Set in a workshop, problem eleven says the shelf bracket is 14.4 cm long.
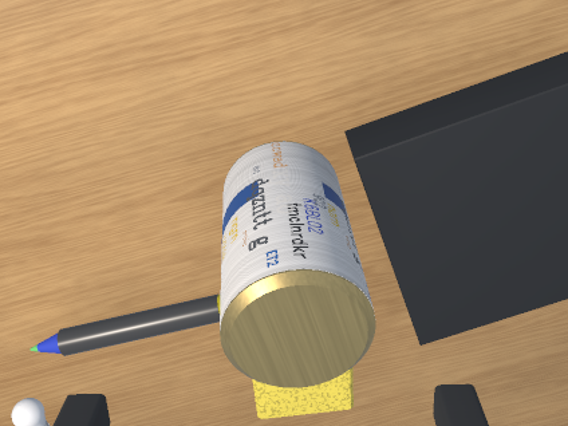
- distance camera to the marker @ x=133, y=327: 40.3 cm
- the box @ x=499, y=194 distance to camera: 34.6 cm
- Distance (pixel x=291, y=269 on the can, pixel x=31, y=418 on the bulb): 27.1 cm
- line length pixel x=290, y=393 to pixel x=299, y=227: 17.2 cm
